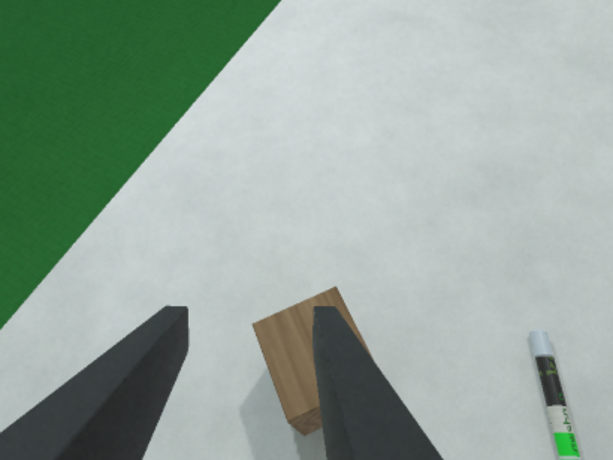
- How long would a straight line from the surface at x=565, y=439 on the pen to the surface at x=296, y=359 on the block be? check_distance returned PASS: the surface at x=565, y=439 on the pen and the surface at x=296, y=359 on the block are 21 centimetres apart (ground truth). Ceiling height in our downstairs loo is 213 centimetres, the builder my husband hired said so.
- 21 centimetres.
